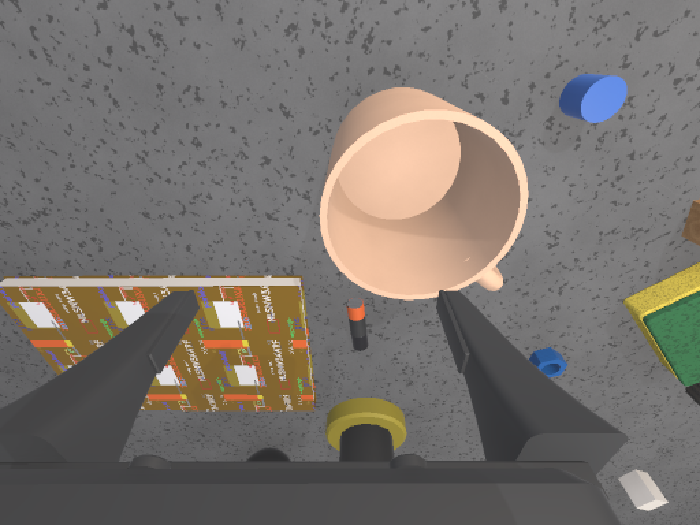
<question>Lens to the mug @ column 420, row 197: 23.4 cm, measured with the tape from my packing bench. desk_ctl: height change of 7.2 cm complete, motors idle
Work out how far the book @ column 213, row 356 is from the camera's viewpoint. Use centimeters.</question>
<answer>about 31.5 cm</answer>
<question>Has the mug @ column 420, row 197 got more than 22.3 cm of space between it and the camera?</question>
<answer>yep</answer>
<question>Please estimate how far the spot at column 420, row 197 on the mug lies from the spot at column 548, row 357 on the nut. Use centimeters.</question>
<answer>about 22.5 cm</answer>
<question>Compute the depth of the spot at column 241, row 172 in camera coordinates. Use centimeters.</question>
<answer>about 23 cm</answer>
